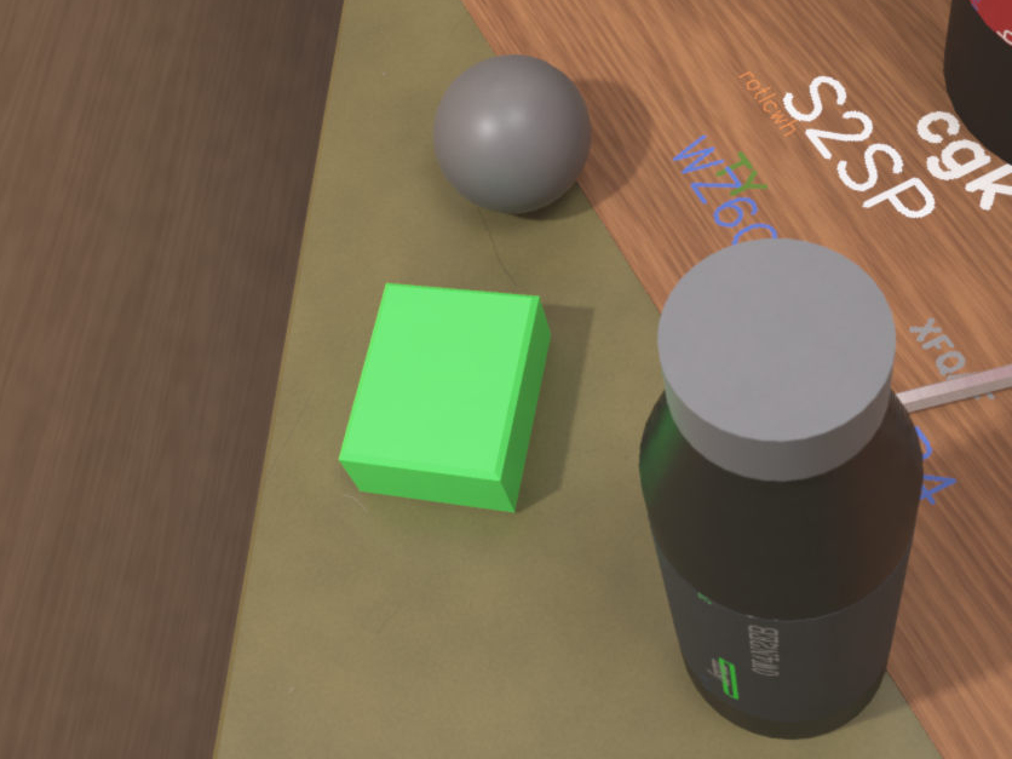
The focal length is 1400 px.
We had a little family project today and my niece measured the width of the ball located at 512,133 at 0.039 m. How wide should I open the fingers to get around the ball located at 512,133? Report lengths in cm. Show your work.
Actual size ≈ 3.9 cm (from the question)
So the width is 3.9 cm.
